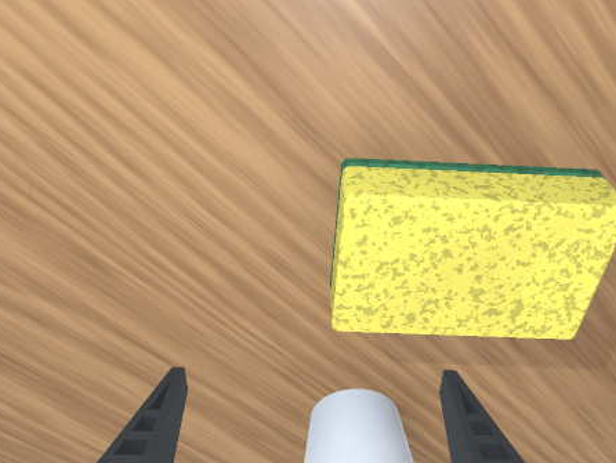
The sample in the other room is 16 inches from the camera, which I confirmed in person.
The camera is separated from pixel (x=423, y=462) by 14 inches.
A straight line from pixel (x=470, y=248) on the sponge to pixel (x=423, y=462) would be 8 inches long.
